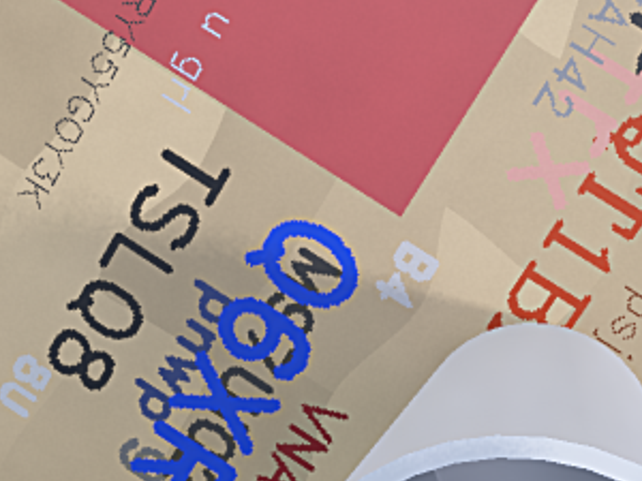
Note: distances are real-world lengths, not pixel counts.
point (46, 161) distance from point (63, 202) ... 10 millimeters.
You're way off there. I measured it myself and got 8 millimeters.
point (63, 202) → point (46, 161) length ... 8 millimeters.
